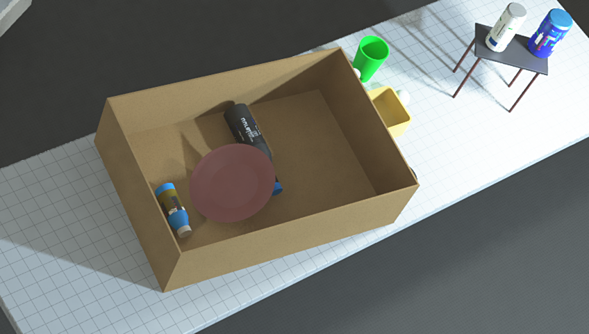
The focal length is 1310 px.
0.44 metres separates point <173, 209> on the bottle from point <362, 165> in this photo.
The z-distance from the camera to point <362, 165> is 2.69 metres.
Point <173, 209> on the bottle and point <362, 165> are 0.44 metres apart.
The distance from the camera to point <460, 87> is 2.84 metres.
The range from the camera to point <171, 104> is 2.54 metres.
